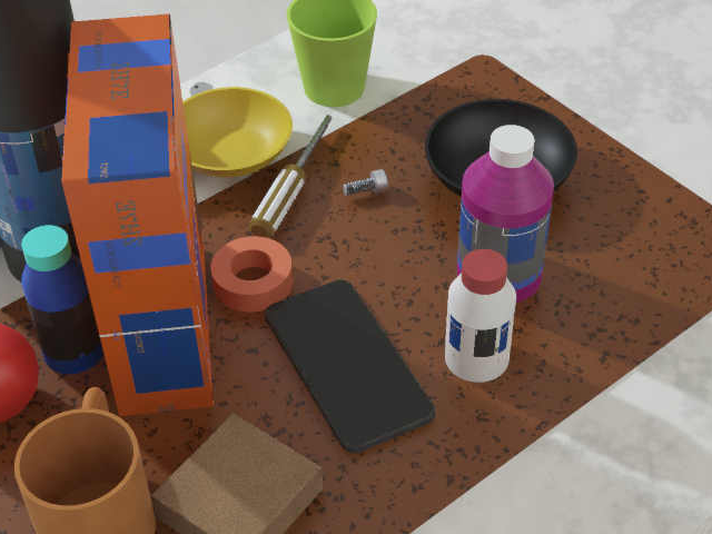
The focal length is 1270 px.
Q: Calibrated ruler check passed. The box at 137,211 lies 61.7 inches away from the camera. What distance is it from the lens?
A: 61.7 inches
